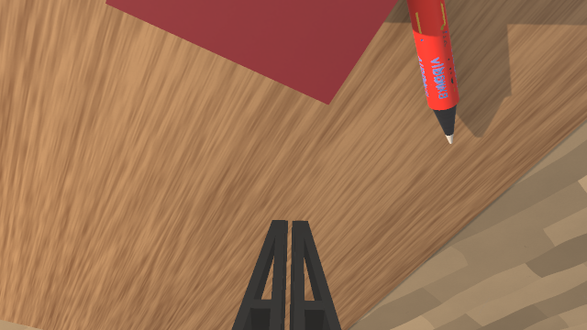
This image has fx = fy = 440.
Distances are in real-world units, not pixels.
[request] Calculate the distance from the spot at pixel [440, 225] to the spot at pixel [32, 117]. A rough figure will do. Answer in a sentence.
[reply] Between the spot at pixel [440, 225] and the spot at pixel [32, 117], the distance is 21 centimetres.
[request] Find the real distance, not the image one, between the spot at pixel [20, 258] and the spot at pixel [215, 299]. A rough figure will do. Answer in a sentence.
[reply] In the real scene, the spot at pixel [20, 258] and the spot at pixel [215, 299] are separated by 11 centimetres, point to point.
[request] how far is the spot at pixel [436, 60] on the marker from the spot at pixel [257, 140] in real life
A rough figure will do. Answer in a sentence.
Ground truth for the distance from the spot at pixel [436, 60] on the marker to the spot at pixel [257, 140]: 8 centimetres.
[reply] Going straight from the spot at pixel [436, 60] on the marker to the spot at pixel [257, 140] covers 8 centimetres.
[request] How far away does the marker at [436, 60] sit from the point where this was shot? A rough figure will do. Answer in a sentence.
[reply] The z-distance from the camera to the marker at [436, 60] is 16 centimetres.
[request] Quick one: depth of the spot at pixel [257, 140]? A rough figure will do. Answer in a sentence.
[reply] The z-distance from the camera to the spot at pixel [257, 140] is 19 centimetres.
